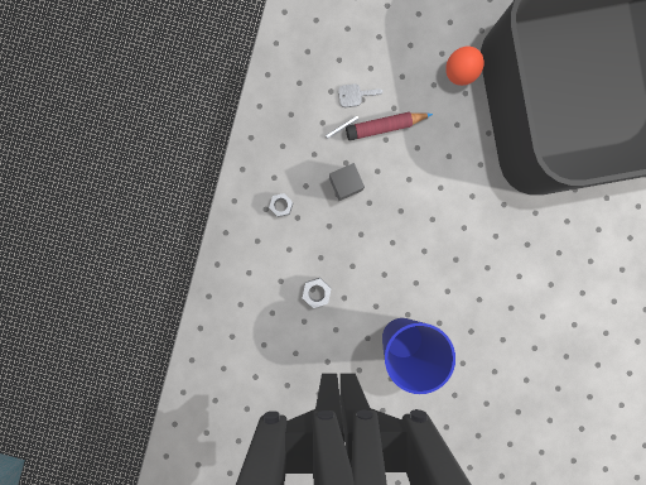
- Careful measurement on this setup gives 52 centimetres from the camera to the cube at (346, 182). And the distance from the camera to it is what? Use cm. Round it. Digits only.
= 52
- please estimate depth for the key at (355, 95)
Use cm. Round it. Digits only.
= 56
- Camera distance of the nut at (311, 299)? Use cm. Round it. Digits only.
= 54
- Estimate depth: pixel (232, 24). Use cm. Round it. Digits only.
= 134
